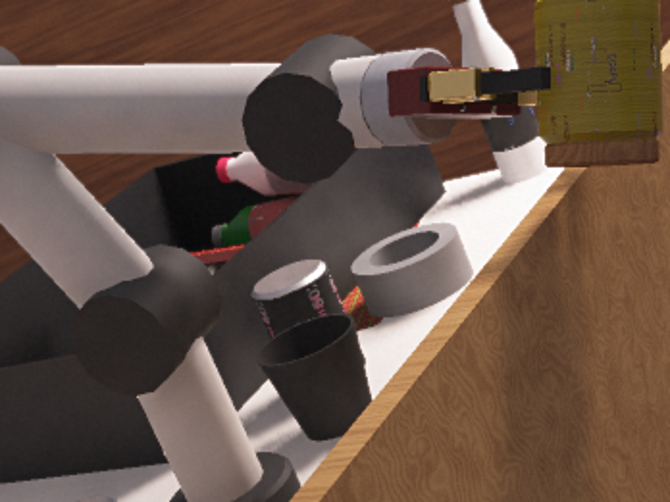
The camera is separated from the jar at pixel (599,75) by 1020 millimeters.
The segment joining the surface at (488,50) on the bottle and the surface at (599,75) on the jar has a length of 824 millimeters.
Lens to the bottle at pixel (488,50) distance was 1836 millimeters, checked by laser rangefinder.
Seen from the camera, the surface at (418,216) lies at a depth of 1892 millimeters.
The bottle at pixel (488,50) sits 1836 millimeters from the camera.
